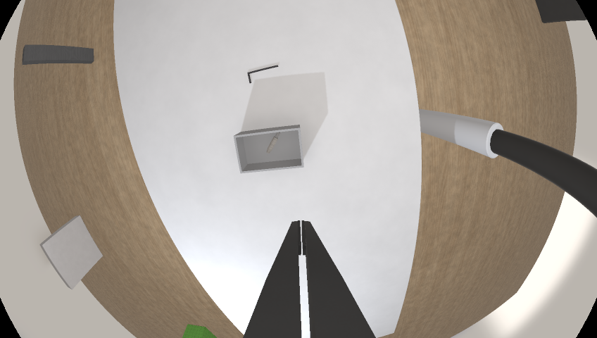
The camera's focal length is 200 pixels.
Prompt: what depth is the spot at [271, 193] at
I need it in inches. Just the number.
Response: 14.9

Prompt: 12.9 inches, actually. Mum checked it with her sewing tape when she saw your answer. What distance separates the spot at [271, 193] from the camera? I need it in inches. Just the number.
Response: 12.9

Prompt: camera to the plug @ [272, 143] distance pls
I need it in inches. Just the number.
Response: 11.4

